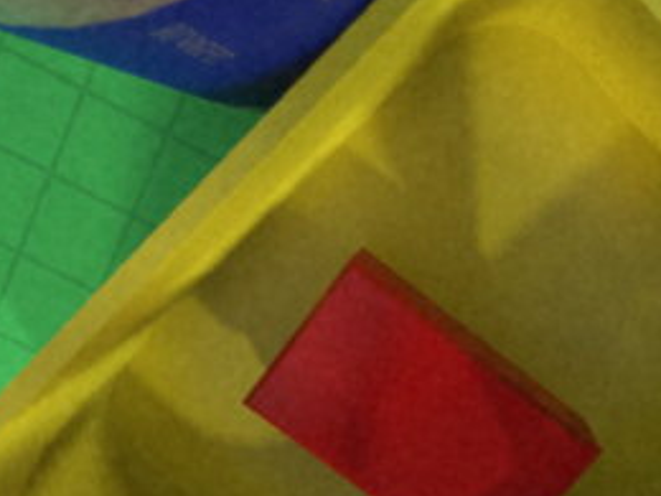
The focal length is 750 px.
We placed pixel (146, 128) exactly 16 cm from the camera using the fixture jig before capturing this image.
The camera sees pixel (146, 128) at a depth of 16 cm.
